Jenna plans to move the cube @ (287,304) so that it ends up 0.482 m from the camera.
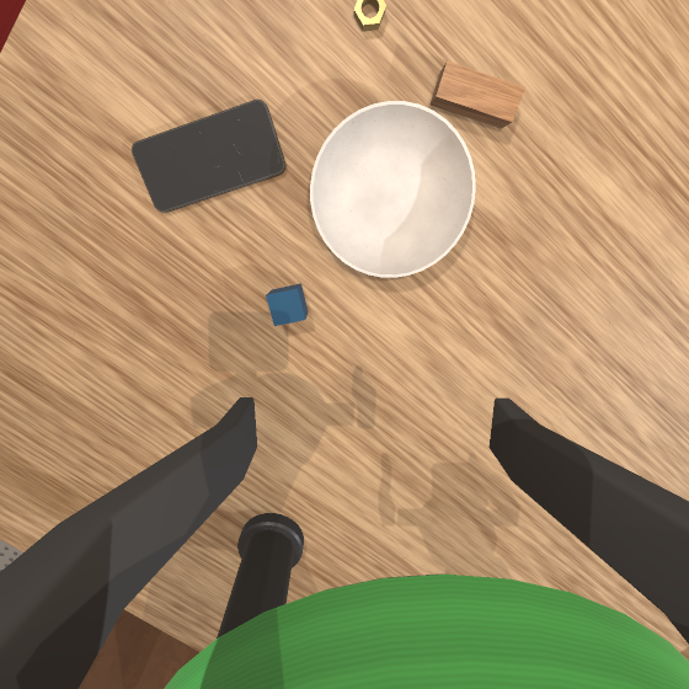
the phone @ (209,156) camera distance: 0.404 m
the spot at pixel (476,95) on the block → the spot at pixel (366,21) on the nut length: 0.122 m
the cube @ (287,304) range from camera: 0.423 m
